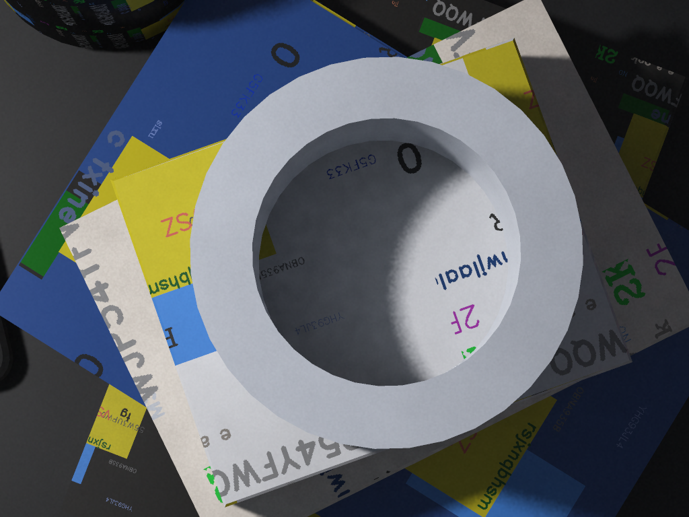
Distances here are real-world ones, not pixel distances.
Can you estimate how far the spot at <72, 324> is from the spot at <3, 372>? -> Around 4.9 cm.
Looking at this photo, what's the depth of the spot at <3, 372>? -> Somewhere near 74.3 cm.
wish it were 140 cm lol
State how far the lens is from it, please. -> Depth: 74.3 cm.
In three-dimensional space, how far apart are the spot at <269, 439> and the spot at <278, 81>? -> Around 12.6 cm, point to point.
